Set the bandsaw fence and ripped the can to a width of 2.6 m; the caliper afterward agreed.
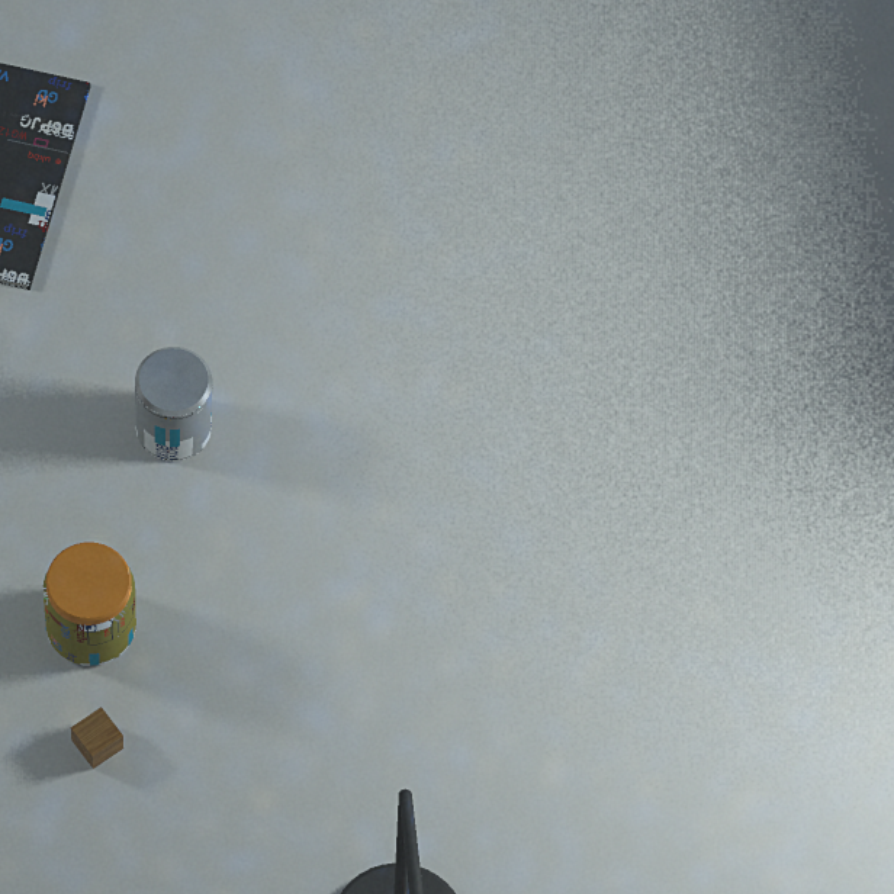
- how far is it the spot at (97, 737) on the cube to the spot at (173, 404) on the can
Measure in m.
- 0.33 m
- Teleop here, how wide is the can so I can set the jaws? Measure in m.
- It looks closer to 0.07 m, so I'd double-check that 2.6 m.
